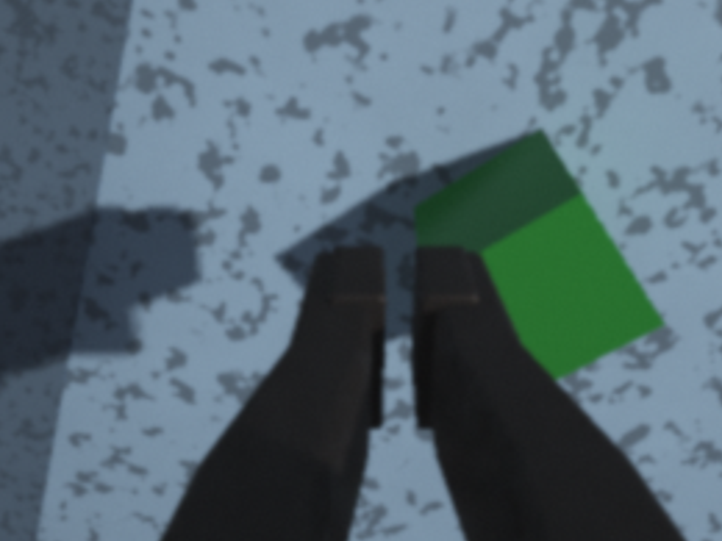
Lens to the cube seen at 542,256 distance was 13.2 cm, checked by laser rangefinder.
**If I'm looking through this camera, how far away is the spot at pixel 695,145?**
Along the camera's viewing axis, the spot at pixel 695,145 is 15.6 cm out.

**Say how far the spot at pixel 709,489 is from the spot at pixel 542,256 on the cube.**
The direct distance between the spot at pixel 542,256 on the cube and the spot at pixel 709,489 works out to 13.1 cm.

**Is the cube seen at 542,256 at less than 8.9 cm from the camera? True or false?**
false

